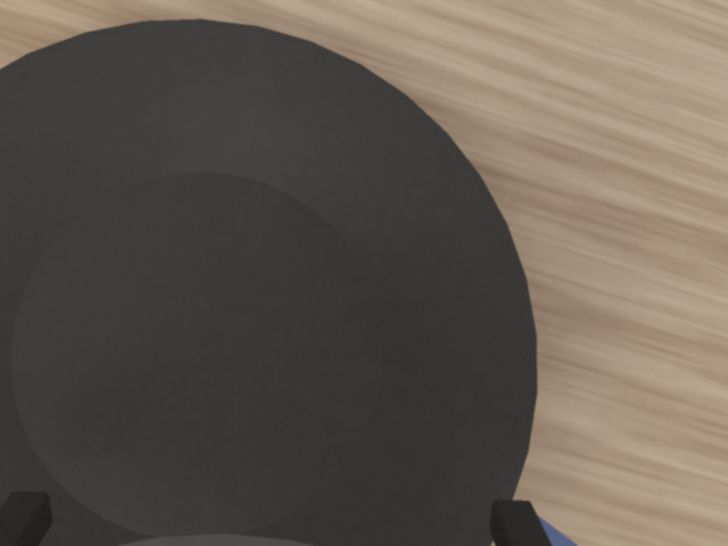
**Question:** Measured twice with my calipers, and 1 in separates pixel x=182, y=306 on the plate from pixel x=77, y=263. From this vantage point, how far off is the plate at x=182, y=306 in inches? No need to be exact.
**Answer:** 6 in.

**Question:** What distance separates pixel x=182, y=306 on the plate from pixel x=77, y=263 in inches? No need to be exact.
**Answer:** 1 in.

